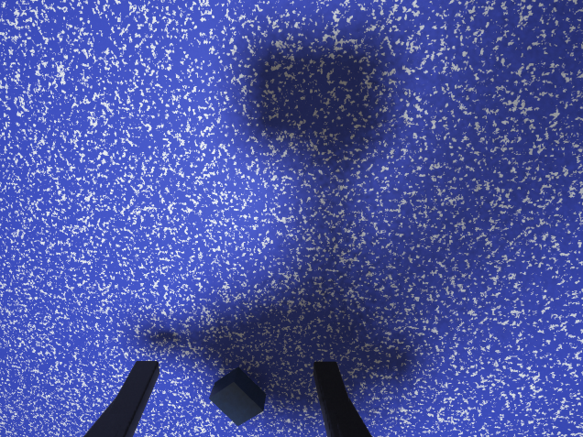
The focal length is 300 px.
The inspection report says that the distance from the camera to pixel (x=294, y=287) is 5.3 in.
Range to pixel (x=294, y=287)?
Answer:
5.3 in
